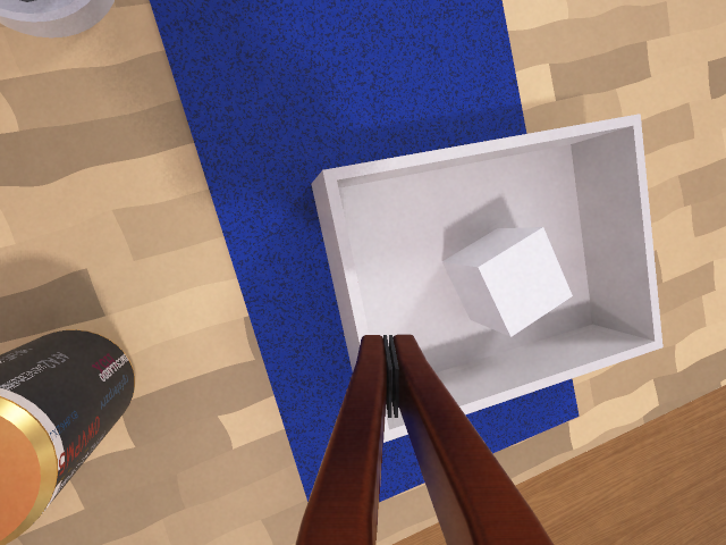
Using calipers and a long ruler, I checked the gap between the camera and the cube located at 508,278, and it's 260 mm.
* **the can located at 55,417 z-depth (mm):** 172
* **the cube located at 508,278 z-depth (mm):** 260
